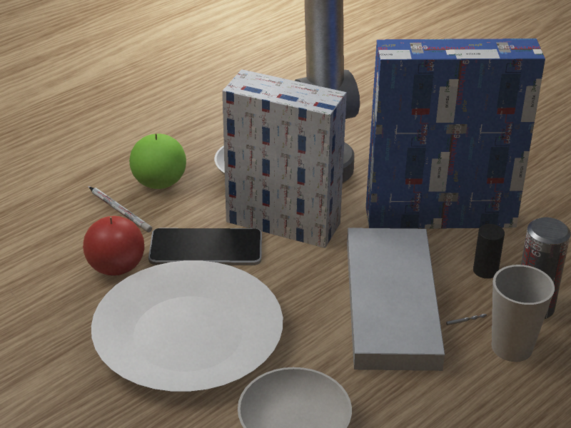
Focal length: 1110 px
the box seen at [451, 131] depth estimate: 150 cm
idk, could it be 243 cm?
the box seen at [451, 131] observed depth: 150 cm
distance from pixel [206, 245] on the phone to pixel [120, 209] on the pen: 15 cm
